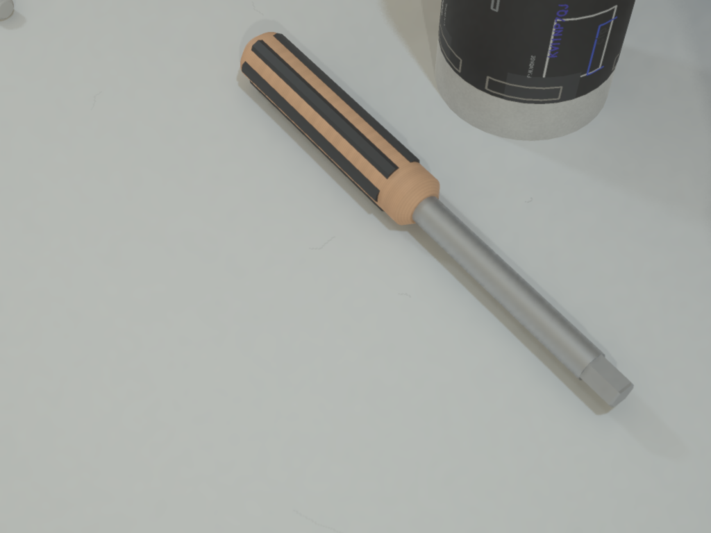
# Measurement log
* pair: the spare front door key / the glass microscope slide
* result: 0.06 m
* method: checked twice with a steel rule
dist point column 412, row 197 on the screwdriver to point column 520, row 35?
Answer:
0.051 m
